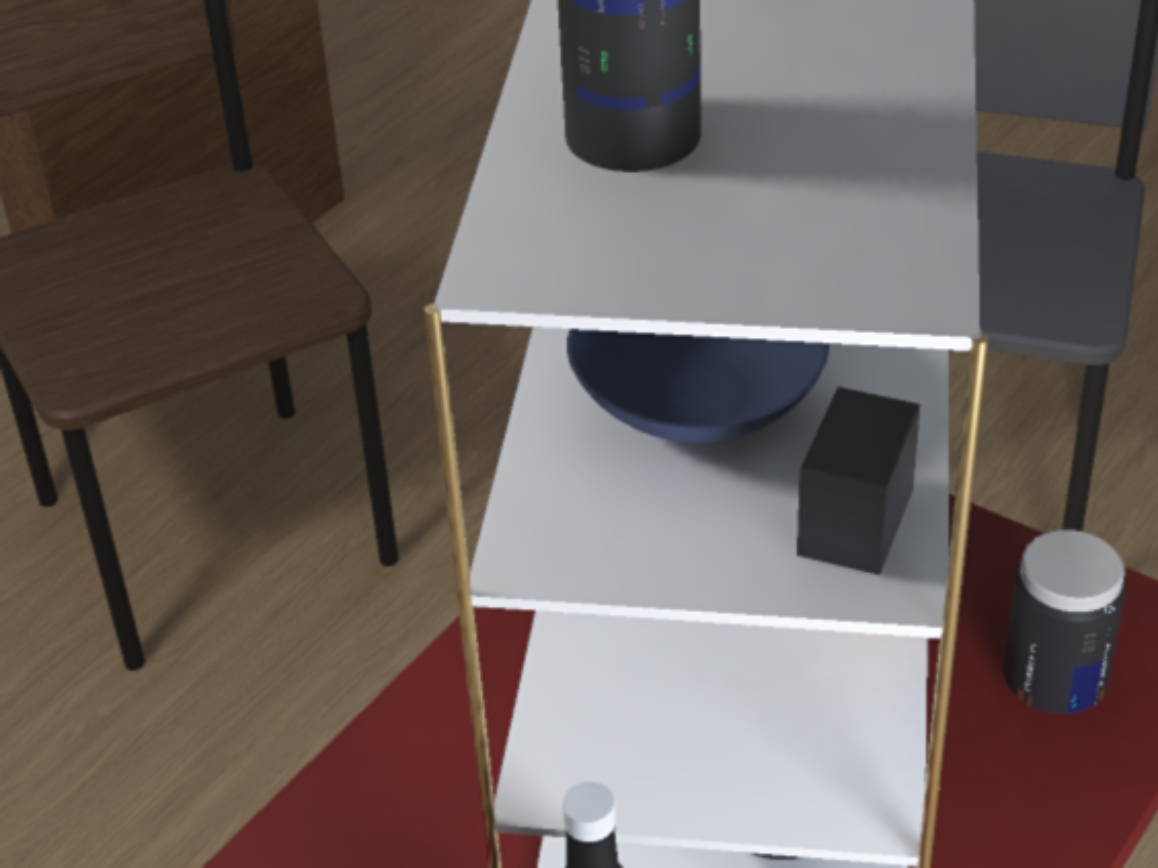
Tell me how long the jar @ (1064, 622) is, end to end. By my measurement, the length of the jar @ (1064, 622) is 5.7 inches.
5.7 inches.

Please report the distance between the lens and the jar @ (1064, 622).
60.6 inches.

